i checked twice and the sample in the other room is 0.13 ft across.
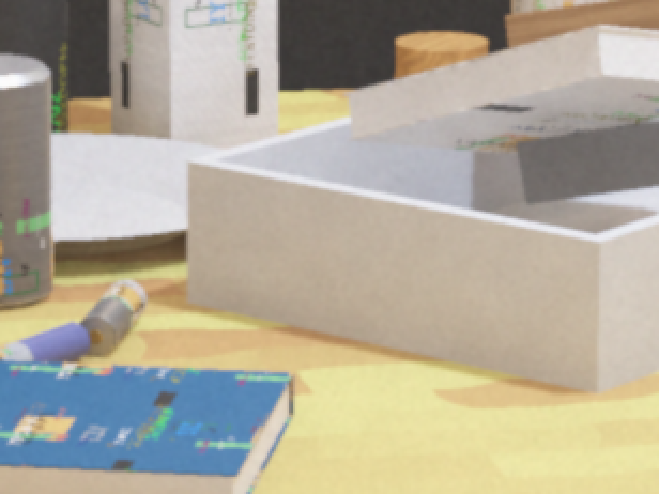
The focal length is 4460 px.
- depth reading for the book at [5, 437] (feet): 6.5
